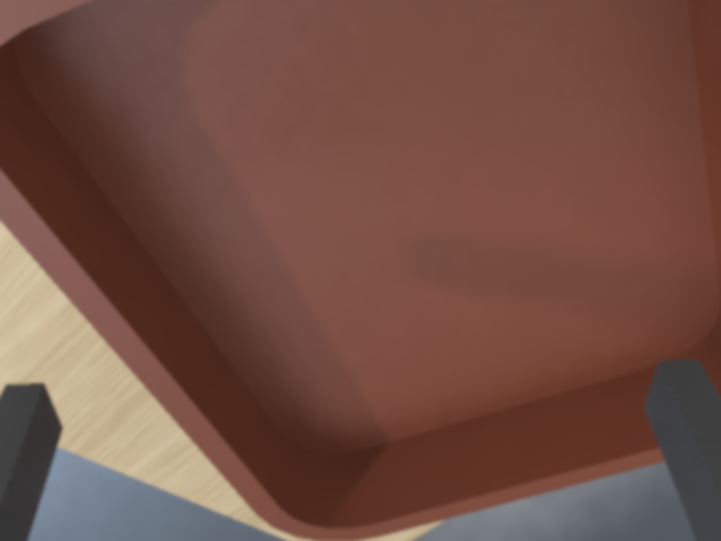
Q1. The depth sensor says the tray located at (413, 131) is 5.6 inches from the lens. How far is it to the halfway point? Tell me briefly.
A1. That would be 2.8 inches.

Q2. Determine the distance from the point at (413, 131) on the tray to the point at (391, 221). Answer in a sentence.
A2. As the crow flies, the point at (413, 131) on the tray to the point at (391, 221) is 0.8 inches.

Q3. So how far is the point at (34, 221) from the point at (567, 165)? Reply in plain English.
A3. Straight-line distance, the point at (34, 221) to the point at (567, 165): 3.8 inches.

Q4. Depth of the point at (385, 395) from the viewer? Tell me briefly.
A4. The point at (385, 395) is at a depth of 7.5 inches.

